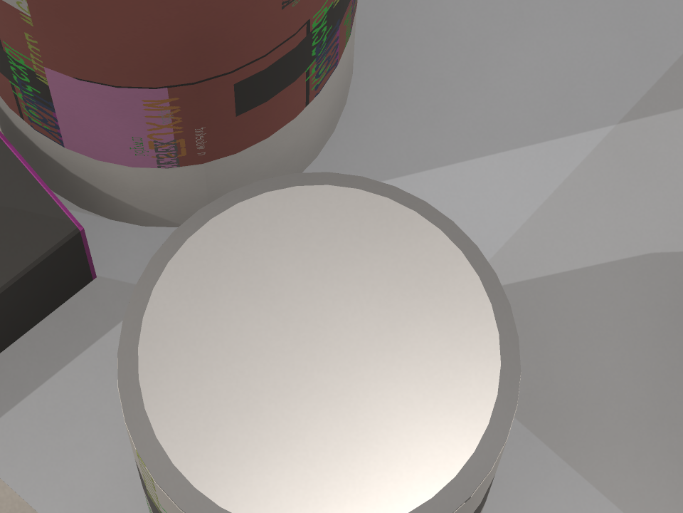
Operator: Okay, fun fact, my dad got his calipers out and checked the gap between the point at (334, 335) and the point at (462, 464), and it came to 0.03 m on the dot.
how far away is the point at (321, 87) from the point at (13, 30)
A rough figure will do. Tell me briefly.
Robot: 0.07 m
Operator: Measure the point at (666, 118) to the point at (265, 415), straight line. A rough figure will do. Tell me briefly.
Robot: Straight line: 0.16 m.
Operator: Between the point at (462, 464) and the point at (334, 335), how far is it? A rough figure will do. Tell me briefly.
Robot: 0.03 m, going by the figure you gave.
